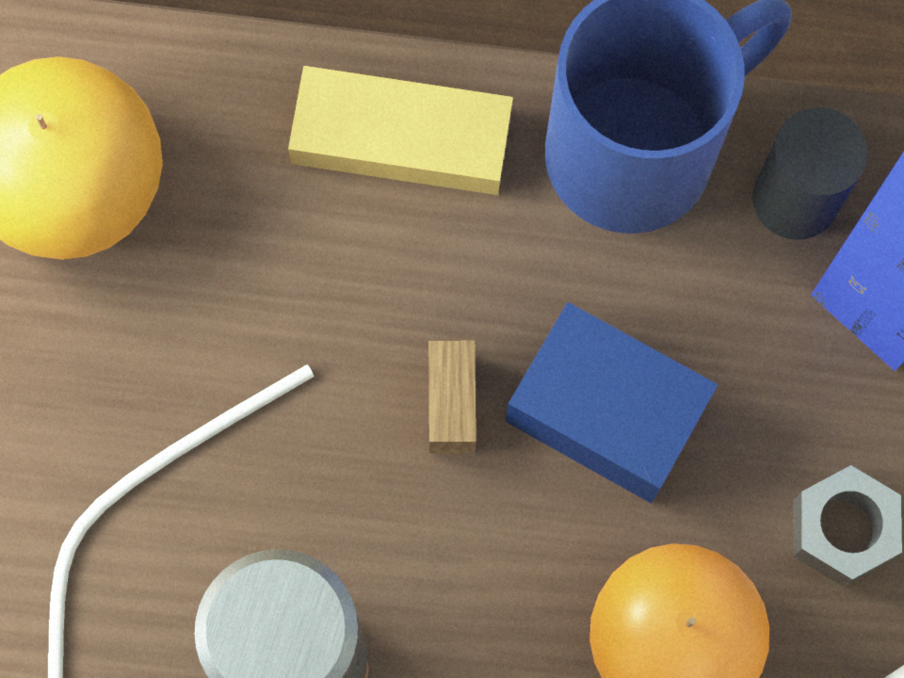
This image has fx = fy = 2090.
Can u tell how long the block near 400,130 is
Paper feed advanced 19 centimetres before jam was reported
8.6 centimetres

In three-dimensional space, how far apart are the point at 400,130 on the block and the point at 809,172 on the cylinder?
16.5 centimetres

